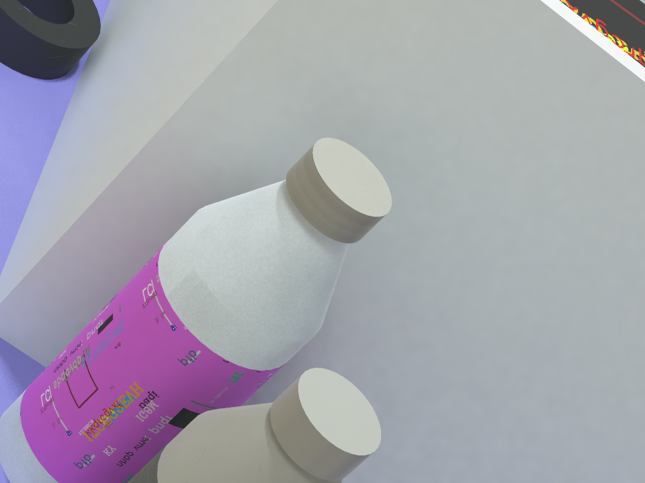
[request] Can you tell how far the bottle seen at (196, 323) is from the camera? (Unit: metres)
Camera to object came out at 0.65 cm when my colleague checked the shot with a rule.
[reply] 0.65 cm can't be right. It looks like about 0.647 meters.
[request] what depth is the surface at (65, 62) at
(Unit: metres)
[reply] 0.852 meters
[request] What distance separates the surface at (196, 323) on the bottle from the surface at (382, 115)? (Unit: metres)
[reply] 0.088 meters
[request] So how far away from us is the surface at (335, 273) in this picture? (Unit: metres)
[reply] 0.651 meters
